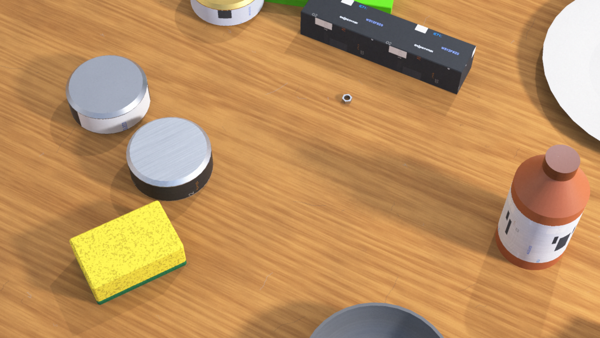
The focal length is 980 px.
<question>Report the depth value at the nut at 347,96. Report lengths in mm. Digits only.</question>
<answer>1056</answer>
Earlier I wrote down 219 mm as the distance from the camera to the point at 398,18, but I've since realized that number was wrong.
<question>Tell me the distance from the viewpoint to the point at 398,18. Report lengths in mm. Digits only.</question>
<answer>1071</answer>
